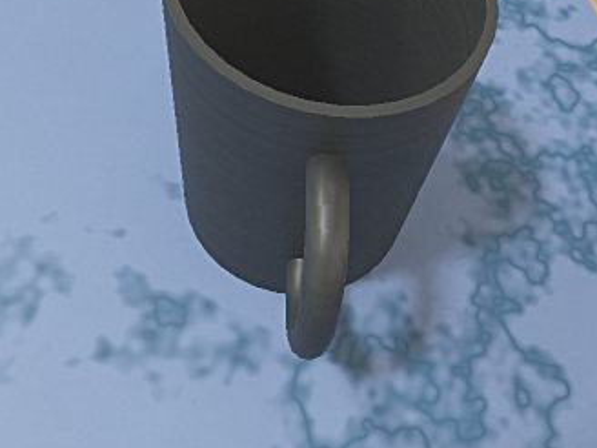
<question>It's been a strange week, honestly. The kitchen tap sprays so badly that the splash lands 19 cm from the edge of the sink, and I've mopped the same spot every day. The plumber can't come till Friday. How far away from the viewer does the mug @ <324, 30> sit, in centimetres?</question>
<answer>22.5 cm.</answer>
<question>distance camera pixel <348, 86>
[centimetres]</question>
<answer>24.4 cm.</answer>
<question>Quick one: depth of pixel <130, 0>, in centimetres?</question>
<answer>28.2 cm.</answer>
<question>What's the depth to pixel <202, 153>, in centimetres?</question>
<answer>17.9 cm.</answer>
